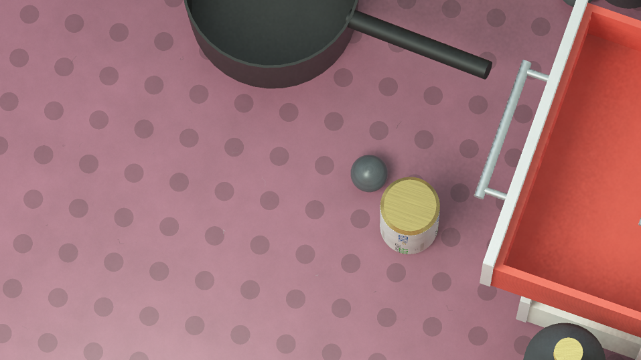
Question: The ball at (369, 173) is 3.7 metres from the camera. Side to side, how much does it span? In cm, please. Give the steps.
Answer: Depth ≈ 370.0 cm (from the question)
Endpoints: (350, 173), (387, 173)
Size in pixels = 387 − 350 = 37 px
Focal length ≈ 3740 px
Physical size = depth × size in pixels / focal length = 370.0 × 37 / 3740 = 3.7 cm
